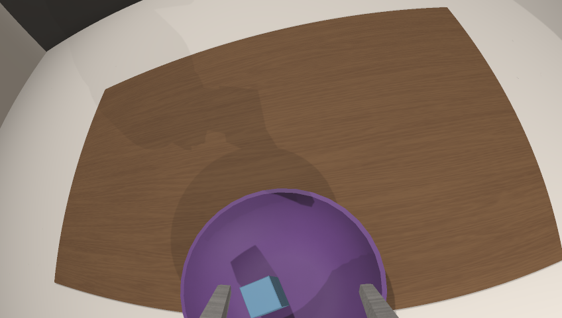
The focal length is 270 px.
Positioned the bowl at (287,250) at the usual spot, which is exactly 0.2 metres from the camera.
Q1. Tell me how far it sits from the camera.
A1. 0.2 metres.

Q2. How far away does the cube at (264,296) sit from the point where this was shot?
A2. Around 0.166 metres.

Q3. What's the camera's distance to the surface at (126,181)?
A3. Around 0.285 metres.

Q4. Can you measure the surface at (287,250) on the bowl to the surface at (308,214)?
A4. Around 0.035 metres.

